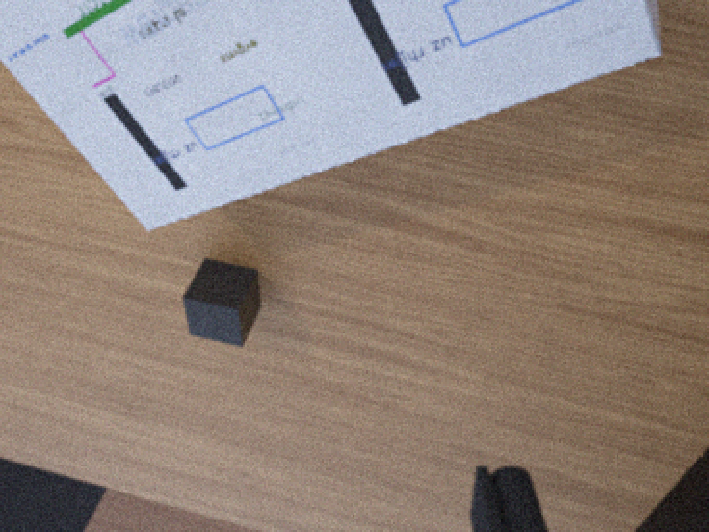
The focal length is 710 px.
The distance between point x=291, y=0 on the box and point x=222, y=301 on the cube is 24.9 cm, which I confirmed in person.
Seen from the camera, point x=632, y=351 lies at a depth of 50 cm.
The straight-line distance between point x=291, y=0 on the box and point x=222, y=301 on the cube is 24.9 cm.
